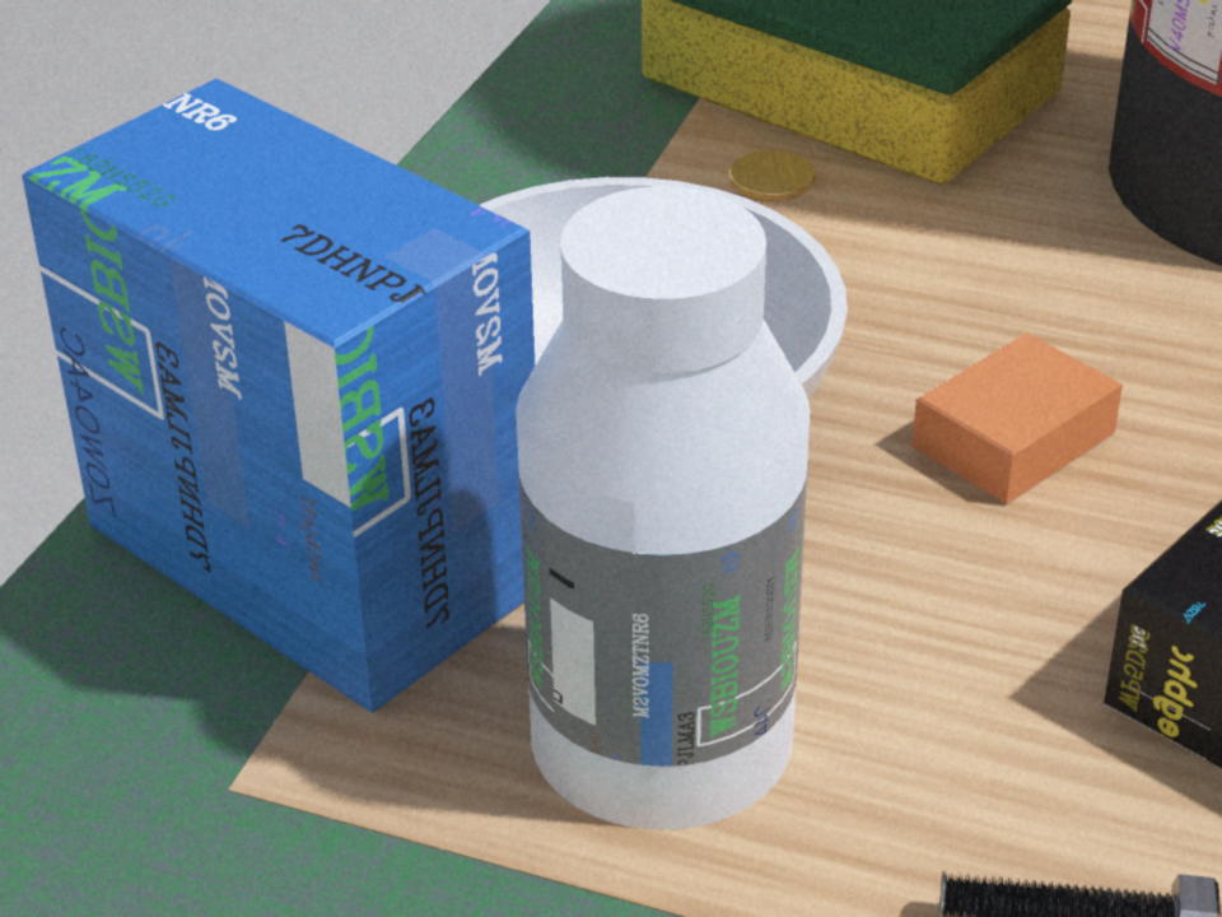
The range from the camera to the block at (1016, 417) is 45 centimetres.
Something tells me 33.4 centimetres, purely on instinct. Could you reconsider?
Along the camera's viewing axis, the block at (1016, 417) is 45 centimetres out.
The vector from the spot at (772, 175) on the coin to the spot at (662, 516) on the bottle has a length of 21.4 centimetres.
